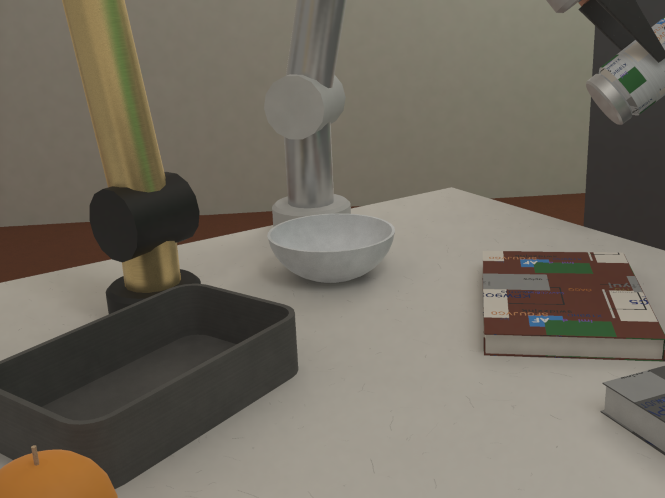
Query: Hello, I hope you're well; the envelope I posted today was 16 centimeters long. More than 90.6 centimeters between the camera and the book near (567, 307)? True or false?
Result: false
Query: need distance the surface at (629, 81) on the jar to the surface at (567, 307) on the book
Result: 25.4 centimeters
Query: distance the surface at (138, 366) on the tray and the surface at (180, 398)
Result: 13.4 centimeters
